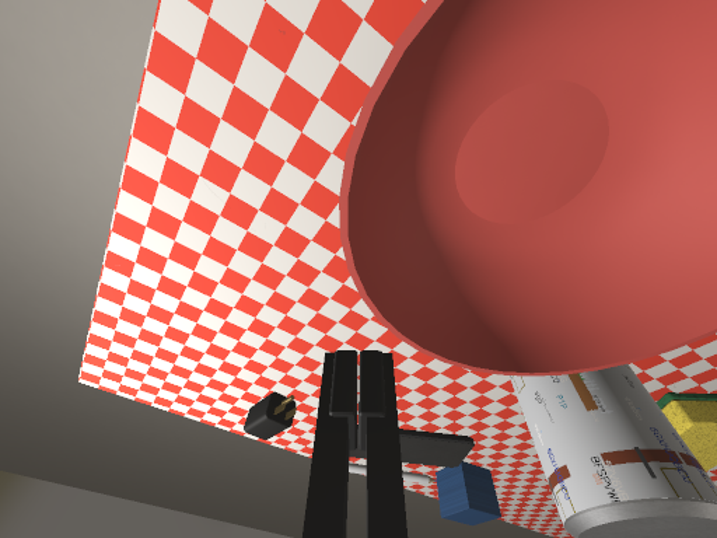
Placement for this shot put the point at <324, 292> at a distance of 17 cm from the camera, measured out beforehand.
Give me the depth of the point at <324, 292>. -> 17 cm
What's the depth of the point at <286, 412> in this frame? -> About 23 cm
